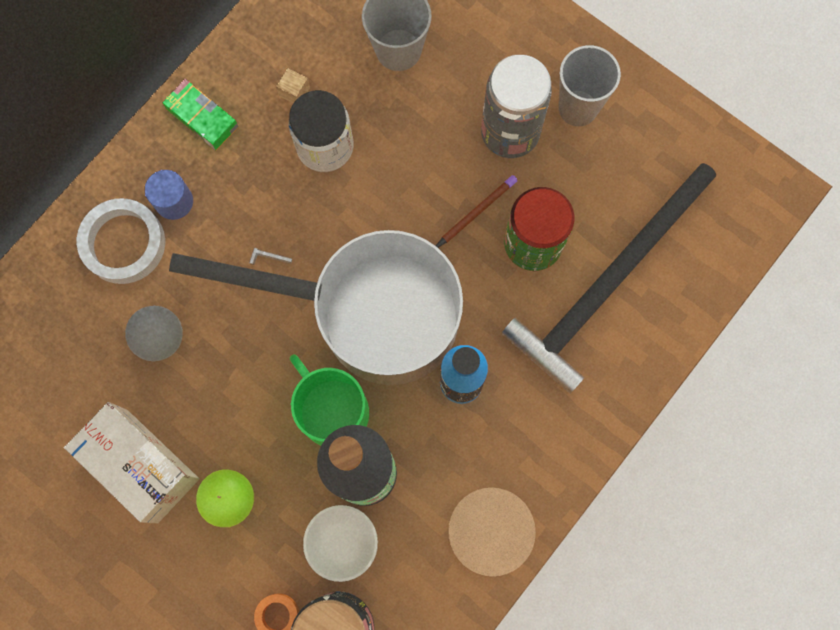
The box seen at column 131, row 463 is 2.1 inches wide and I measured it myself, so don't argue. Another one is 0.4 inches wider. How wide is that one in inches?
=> 2.5
